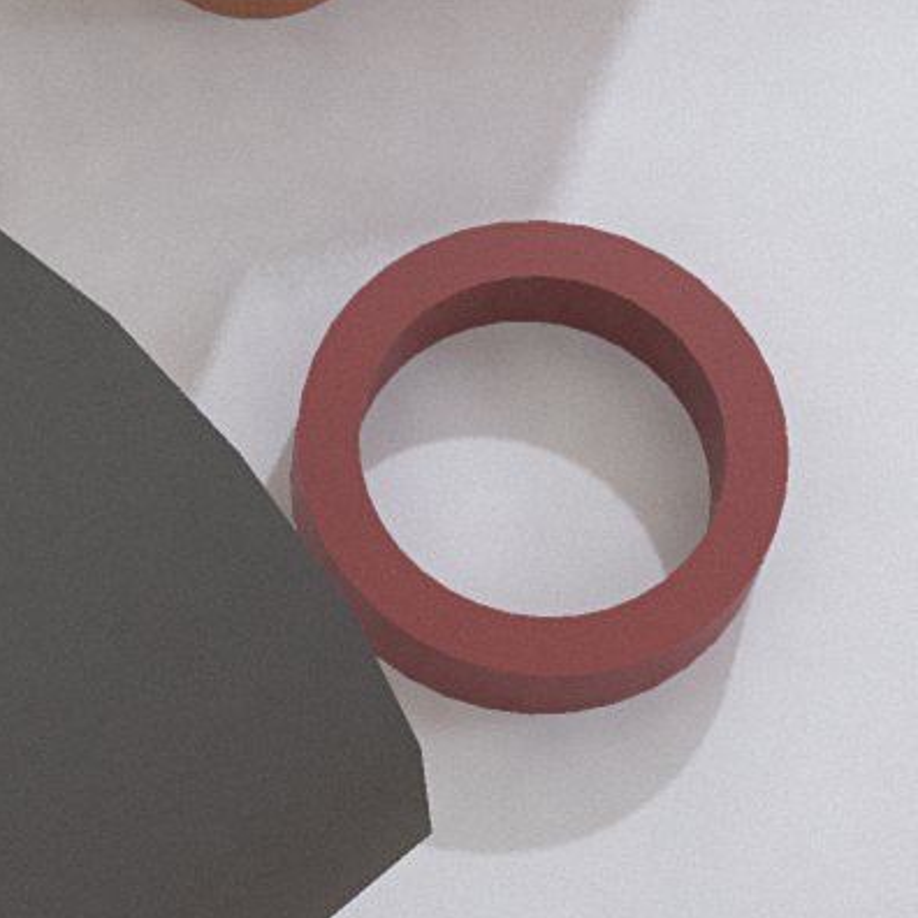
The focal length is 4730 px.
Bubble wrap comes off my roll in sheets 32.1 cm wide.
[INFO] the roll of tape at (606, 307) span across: 10.1 cm
